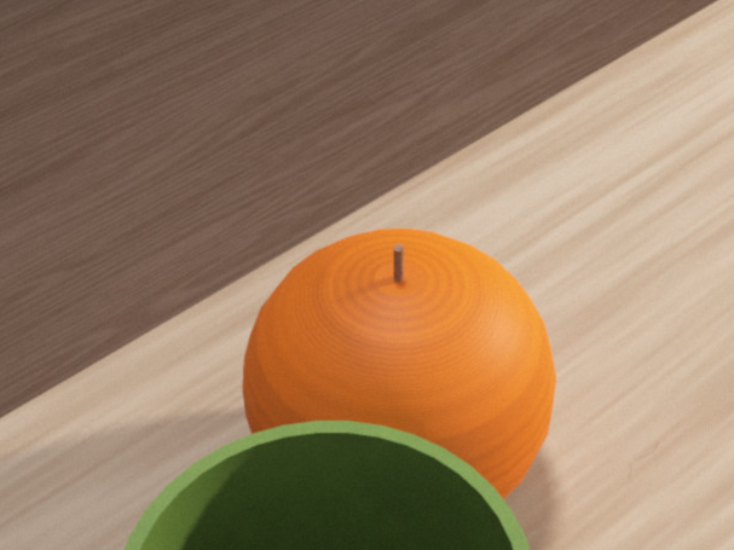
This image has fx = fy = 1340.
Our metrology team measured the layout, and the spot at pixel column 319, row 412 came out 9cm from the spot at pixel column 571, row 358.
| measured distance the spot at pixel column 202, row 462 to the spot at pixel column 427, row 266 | 7cm |
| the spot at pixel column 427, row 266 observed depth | 25cm |
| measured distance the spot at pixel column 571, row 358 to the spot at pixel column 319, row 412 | 9cm |
